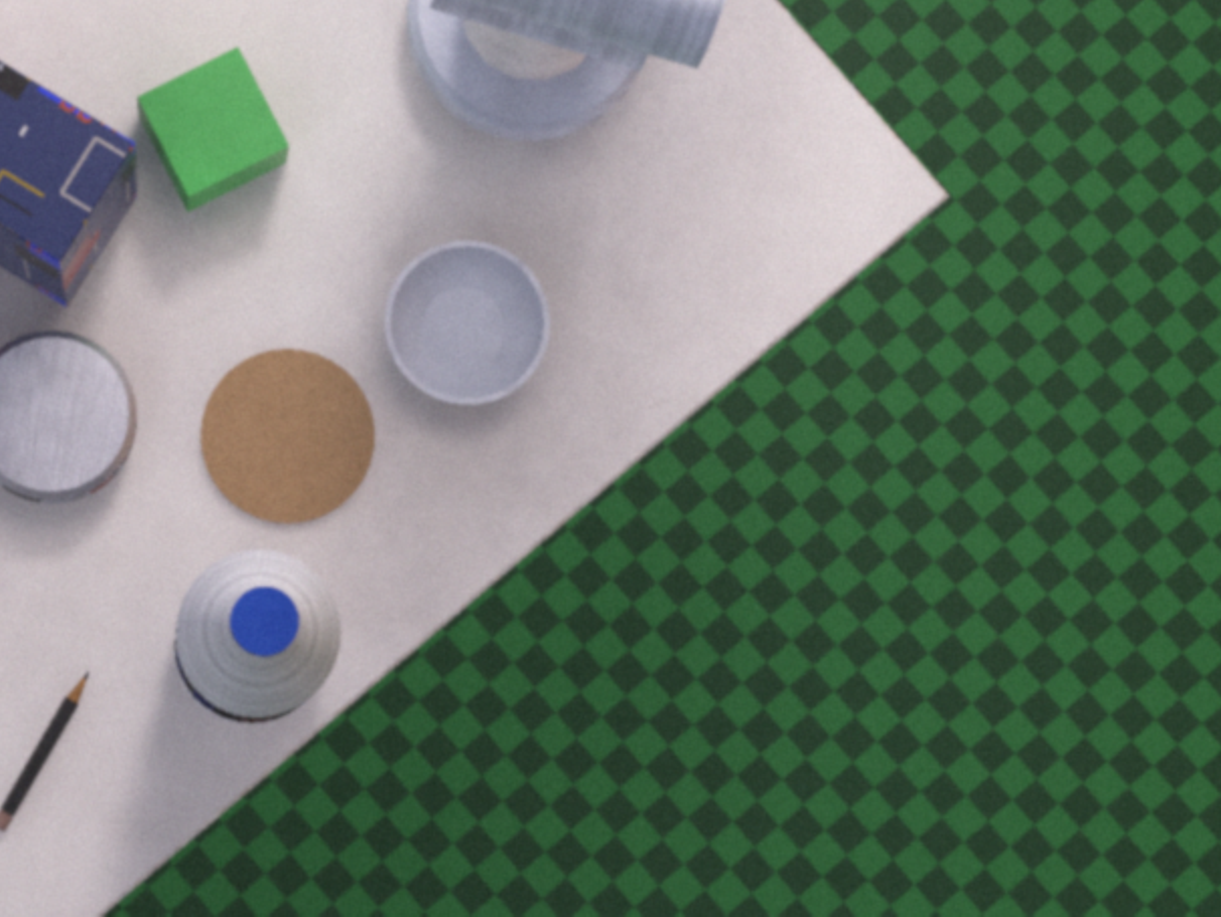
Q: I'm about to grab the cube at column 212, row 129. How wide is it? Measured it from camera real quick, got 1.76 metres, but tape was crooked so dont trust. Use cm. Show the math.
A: Depth ≈ 213.1 cm
Endpoints: (160, 155), (265, 103)
Span in pixels = sqrt((265 - 160)^2 + (155 - 103)^2) = 117 px
Focal length ≈ 4270 px
Physical span = depth * span in pixels / focal length = 213.1 * 117 / 4270 = 5.8 cm
